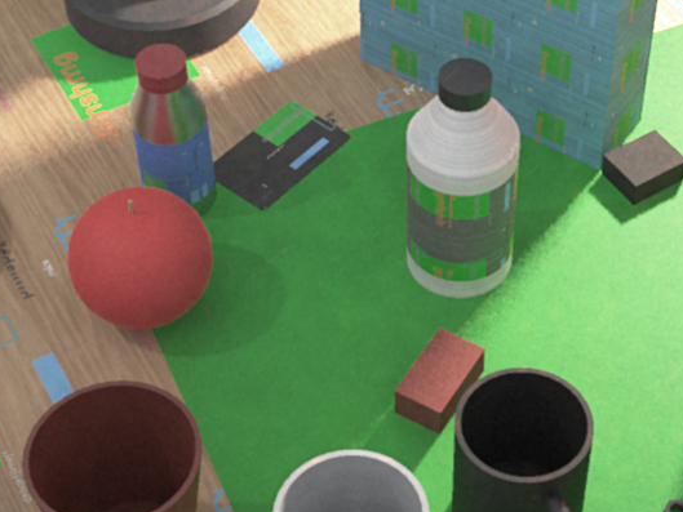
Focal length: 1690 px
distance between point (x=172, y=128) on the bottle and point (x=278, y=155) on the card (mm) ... 114
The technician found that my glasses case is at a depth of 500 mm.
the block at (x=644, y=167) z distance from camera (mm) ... 1061
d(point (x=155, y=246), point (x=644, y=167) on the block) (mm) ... 318
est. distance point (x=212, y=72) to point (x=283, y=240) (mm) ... 163
